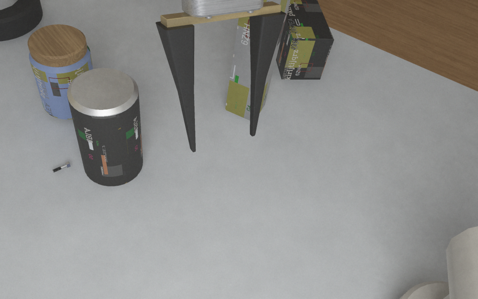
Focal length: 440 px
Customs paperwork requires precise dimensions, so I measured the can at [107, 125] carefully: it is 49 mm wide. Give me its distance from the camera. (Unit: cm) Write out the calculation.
Real size ≈ 4.9 cm (as stated)
Edge pixels: (76, 134), (140, 119)
Size in the image = √((140 − 76)² + (134 − 119)²) = 66 px
Depth = focal length × real size ÷ size in the image = 440 × 4.9 ÷ 66 = 32.7 cm
